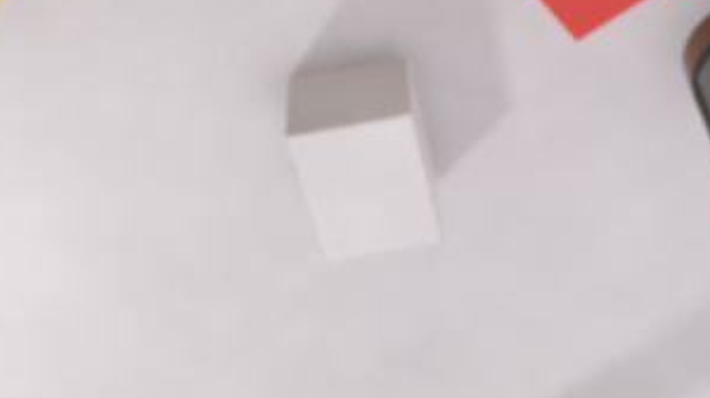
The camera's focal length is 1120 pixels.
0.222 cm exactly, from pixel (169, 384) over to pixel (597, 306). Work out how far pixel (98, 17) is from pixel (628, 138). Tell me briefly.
About 0.226 m.
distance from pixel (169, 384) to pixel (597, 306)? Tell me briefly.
That 0.222 cm doesn't fit this picture. I'd estimate 0.222 m.
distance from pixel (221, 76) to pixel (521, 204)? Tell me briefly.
The distance is about 0.148 m.
